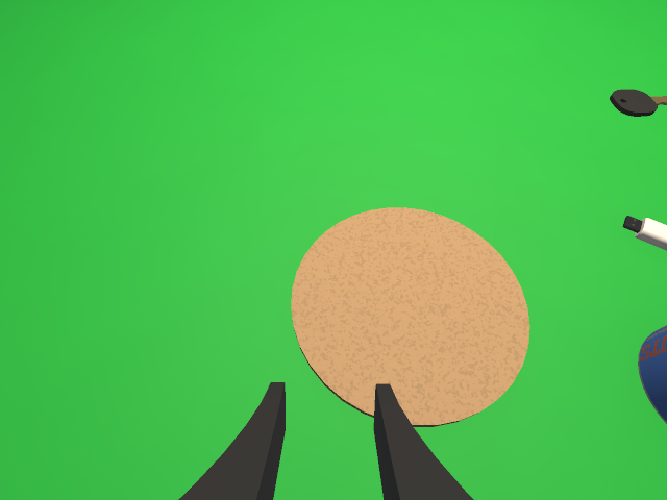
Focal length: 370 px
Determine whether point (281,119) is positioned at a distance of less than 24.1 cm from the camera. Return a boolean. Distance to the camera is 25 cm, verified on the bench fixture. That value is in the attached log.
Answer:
false
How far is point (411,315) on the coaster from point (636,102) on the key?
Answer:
23.5 cm
